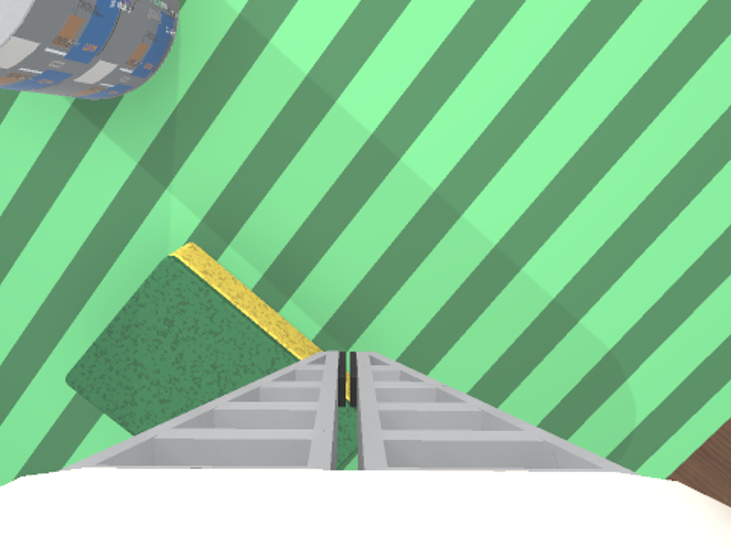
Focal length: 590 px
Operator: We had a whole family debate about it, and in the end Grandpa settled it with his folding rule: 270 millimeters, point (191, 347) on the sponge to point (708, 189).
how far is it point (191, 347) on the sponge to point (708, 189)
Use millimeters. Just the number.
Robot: 270
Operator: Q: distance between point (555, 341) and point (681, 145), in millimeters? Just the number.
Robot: 117
